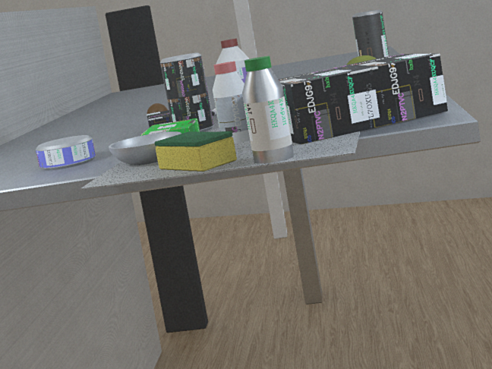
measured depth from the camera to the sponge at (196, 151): 98.4 centimeters.
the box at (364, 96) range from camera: 106.2 centimeters.
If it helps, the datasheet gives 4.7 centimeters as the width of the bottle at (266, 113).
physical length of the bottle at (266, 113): 12.1 centimeters.
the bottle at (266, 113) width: 4.7 centimeters.
